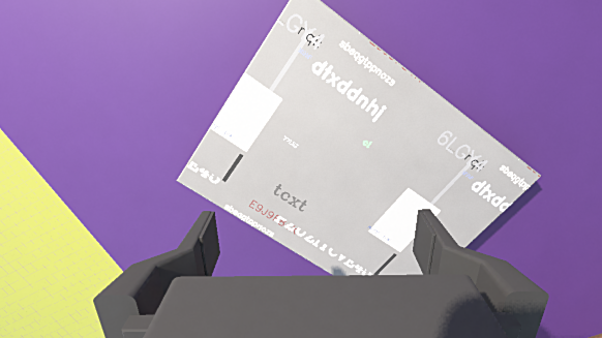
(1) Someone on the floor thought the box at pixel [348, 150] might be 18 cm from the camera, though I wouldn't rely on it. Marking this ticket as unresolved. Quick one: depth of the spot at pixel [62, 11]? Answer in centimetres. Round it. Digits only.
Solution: 22
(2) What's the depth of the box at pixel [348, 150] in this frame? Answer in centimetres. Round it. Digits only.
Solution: 23
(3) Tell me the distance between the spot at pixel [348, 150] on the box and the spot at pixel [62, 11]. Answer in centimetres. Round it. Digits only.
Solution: 21
